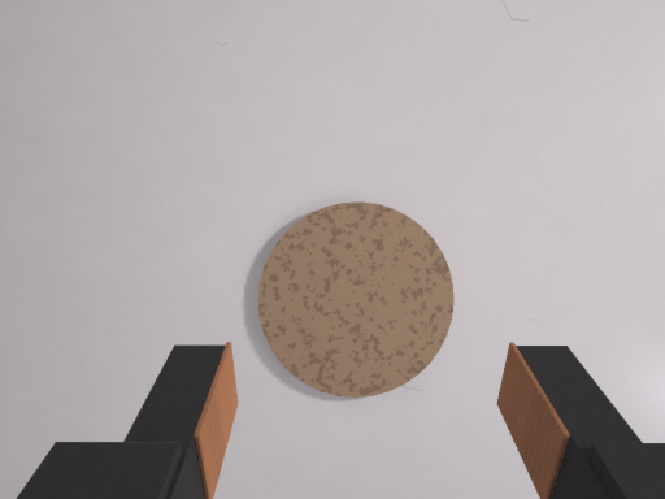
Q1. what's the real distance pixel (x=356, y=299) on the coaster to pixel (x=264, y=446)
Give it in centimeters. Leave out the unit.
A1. 9.4

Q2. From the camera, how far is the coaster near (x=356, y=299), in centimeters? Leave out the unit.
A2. 23.2

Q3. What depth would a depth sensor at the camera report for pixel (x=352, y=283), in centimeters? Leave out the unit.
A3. 23.1

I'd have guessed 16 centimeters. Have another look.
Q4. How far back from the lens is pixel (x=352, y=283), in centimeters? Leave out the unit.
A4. 23.1

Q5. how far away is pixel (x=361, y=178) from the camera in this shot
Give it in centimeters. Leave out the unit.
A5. 23.3

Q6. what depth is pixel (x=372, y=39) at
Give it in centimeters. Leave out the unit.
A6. 23

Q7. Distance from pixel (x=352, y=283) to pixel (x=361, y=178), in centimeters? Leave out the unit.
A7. 5.6

